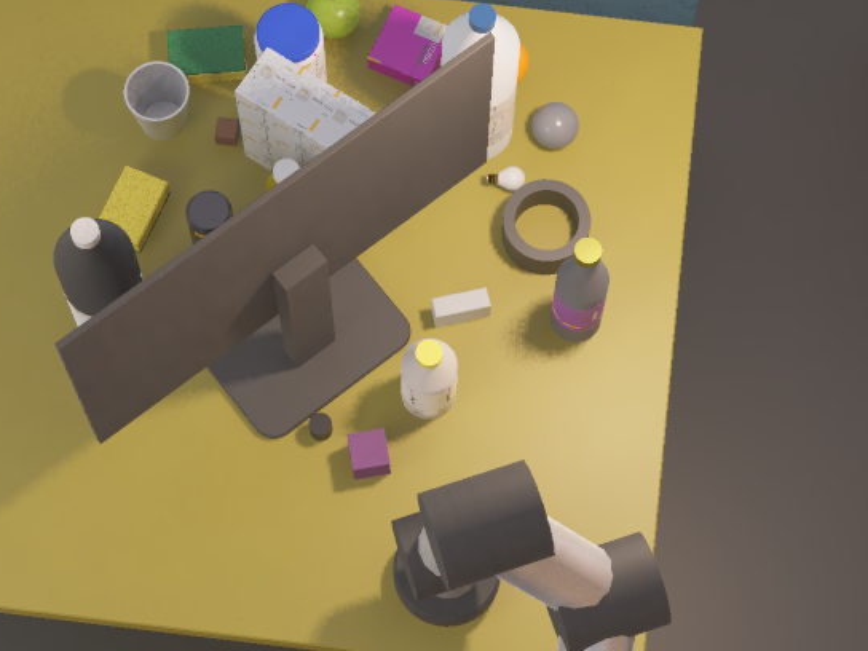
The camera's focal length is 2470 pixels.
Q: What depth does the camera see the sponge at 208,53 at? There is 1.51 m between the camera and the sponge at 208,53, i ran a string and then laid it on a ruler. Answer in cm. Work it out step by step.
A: Distance from the camera ≈ 151.0 cm (your figure)
So the depth is 151.0 cm.
